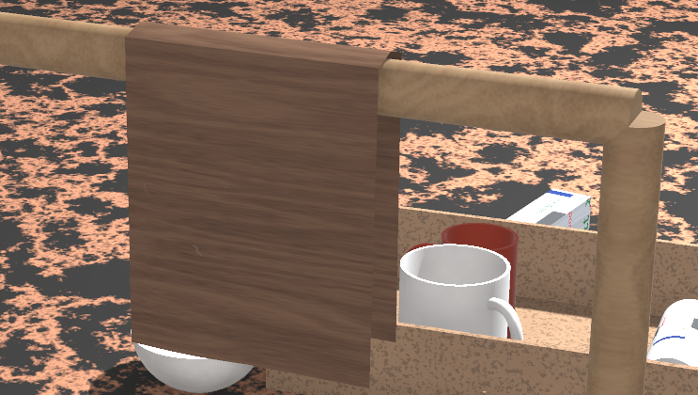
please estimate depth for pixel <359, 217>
84.8 cm.
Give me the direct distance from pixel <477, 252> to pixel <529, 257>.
15 cm.
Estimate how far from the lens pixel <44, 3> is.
267 cm.
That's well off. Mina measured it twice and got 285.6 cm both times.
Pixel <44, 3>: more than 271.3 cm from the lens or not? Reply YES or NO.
YES.
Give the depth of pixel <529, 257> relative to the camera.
173.1 cm.
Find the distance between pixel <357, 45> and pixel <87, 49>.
170.9 cm.
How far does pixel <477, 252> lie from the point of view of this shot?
158.3 cm.
